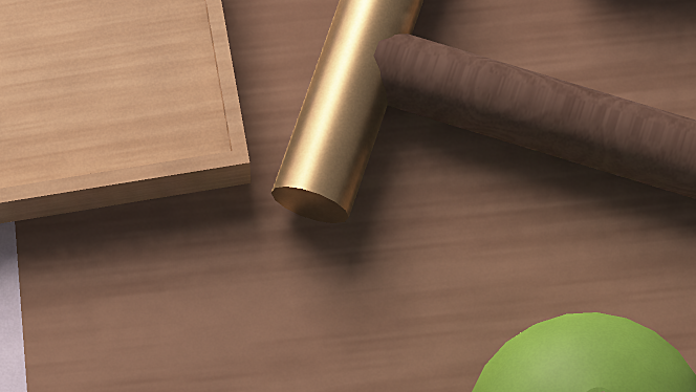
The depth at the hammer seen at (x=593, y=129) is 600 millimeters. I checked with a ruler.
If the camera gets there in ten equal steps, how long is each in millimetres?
That comes to 60 millimeters.
